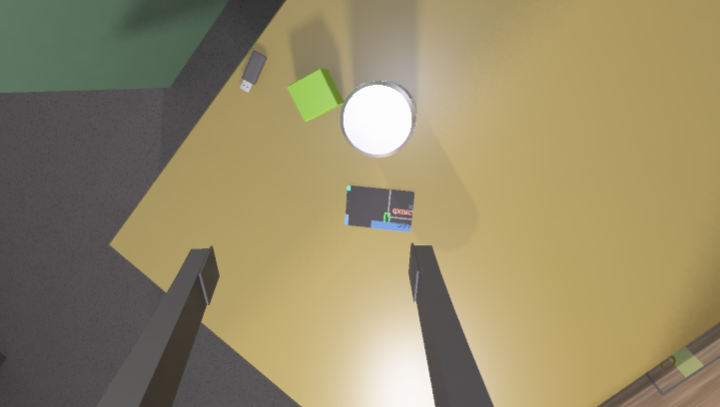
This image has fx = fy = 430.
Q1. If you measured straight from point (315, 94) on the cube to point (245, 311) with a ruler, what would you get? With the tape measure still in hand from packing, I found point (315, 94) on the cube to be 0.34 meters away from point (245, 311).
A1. 0.34 meters

